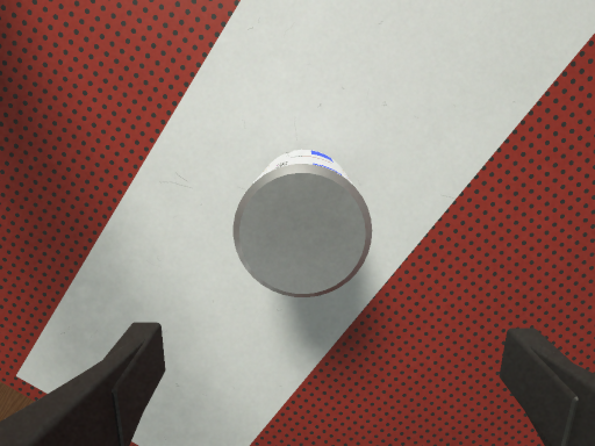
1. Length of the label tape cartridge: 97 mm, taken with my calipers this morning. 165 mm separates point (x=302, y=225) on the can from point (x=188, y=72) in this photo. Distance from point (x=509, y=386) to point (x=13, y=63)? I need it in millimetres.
365 mm.
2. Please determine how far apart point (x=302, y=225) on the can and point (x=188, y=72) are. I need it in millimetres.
165 mm.
